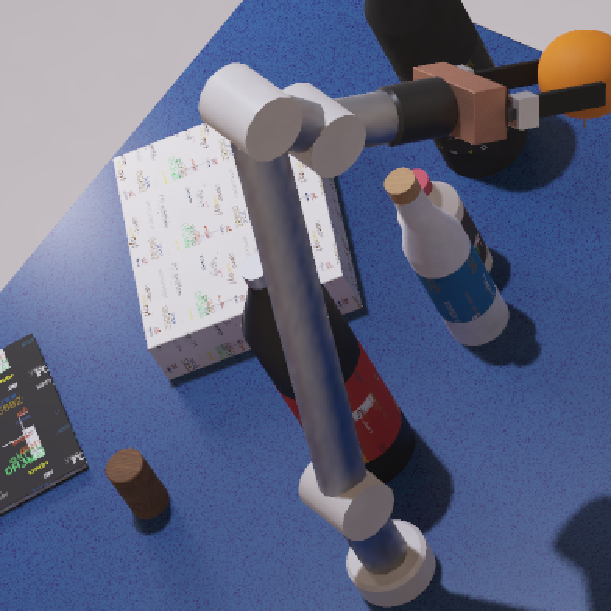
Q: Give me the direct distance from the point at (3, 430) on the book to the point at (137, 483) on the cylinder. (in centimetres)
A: 22 cm
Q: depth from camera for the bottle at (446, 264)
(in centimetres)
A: 392 cm
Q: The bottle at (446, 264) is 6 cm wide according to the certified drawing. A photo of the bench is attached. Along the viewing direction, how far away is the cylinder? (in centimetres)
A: 414 cm
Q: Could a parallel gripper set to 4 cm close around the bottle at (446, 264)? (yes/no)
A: no
